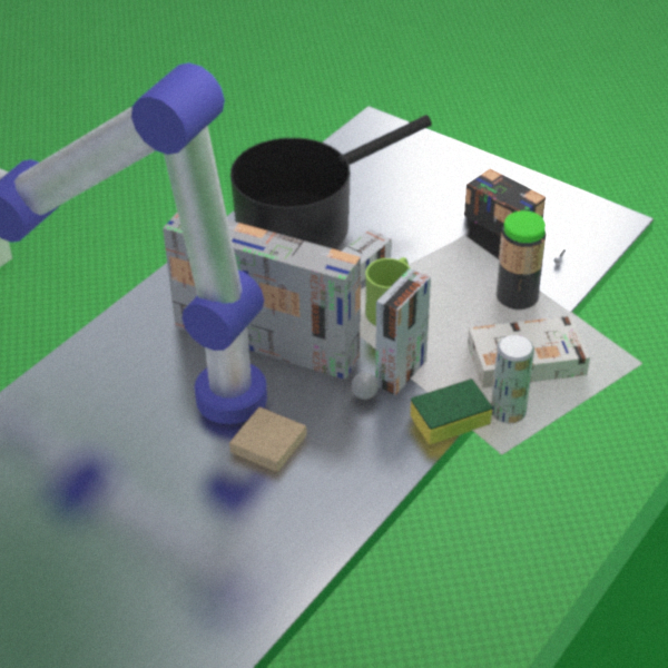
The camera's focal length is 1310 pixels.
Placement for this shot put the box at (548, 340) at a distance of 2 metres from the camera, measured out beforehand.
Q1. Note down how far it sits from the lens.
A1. 2 metres.

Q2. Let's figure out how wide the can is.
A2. 0.05 metres.

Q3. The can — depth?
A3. 1.86 metres.

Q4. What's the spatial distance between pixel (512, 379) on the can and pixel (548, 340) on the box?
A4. 0.17 metres.

